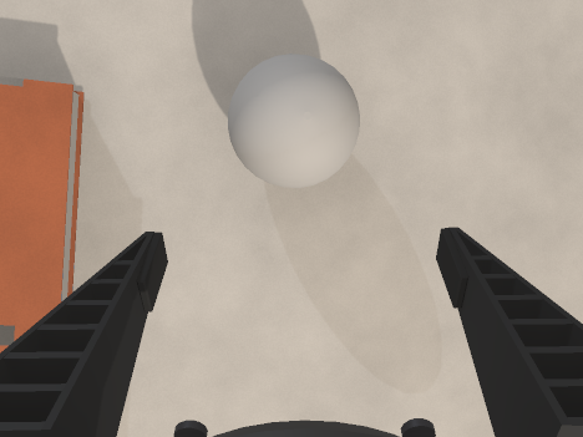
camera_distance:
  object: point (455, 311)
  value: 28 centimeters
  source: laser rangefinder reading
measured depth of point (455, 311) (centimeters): 28
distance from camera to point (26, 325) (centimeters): 22
